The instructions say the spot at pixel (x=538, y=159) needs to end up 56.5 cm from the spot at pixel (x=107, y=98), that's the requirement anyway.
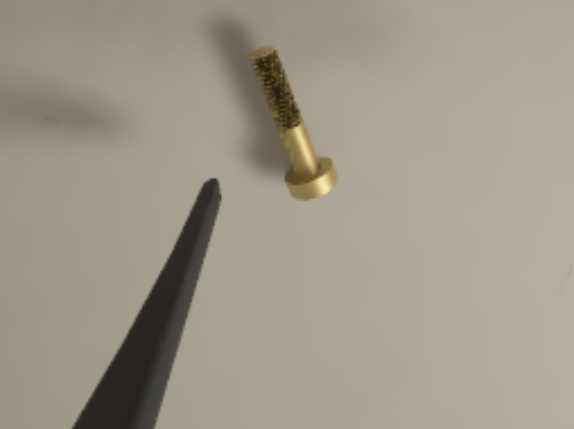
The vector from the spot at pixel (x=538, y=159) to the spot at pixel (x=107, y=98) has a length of 8.7 cm.
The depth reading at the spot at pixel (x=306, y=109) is 11.3 cm.
